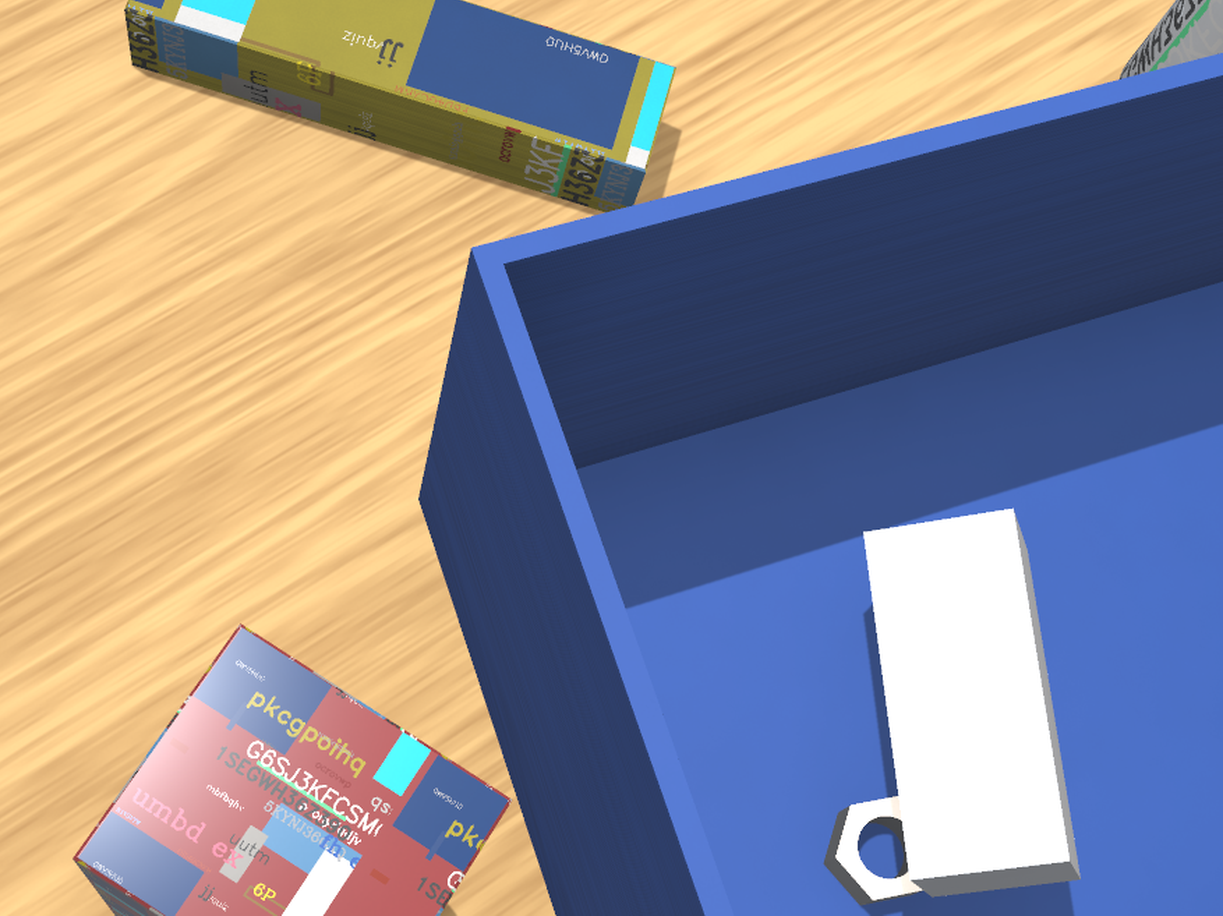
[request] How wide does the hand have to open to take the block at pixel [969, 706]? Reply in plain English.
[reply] Looks like 5.1 centimeters.
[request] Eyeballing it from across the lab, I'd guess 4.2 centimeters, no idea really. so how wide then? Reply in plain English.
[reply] My estimate is 5.1 centimeters.
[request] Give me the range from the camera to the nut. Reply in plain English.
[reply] The depth is 68.7 centimeters.
